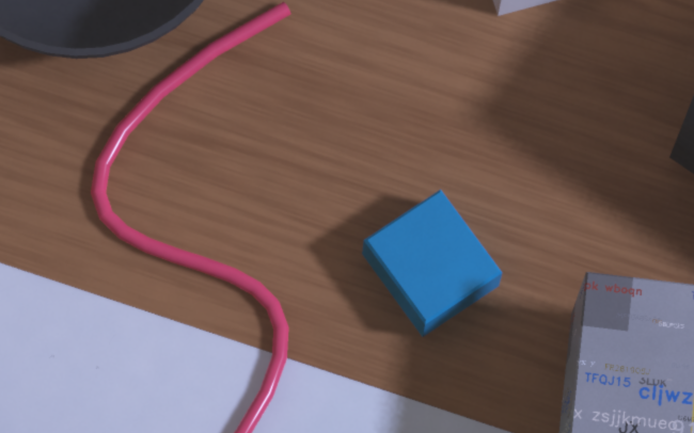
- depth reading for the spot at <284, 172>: 1.38 metres
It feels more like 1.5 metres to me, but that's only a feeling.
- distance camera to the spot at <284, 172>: 1.38 metres
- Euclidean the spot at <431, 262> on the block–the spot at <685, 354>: 0.11 metres
